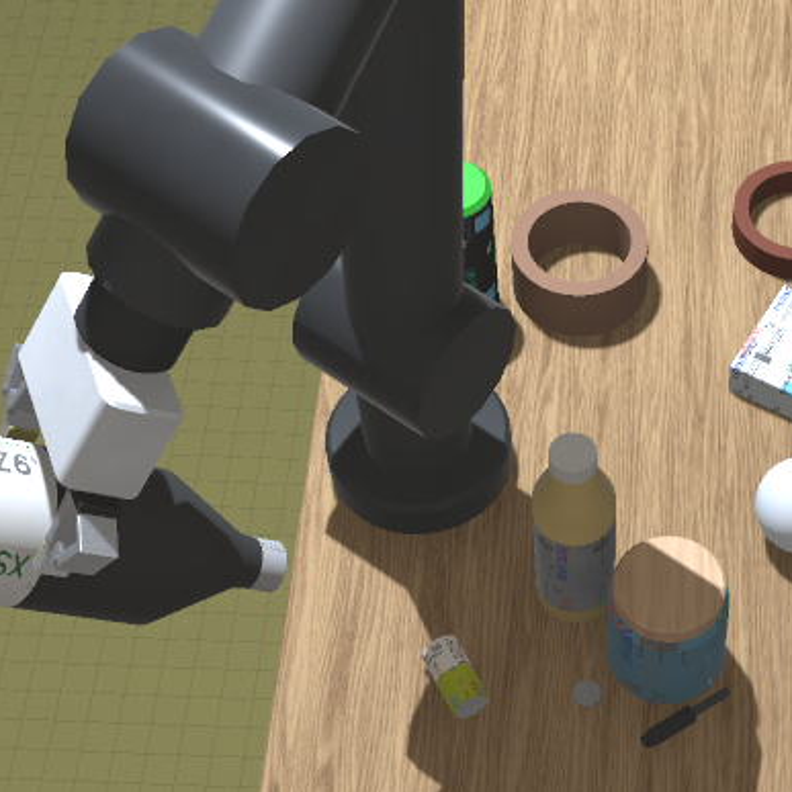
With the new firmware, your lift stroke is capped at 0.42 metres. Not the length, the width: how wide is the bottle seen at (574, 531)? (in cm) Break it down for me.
Distance from the camera ≈ 132.5 cm
Edges: (535, 526), (614, 526)
Span in the image = 614 − 535 = 79 px
Focal length ≈ 2090 px
True span = distance from the camera × span in the image / focal length = 132.5 × 79 / 2090 = 5.0 cm
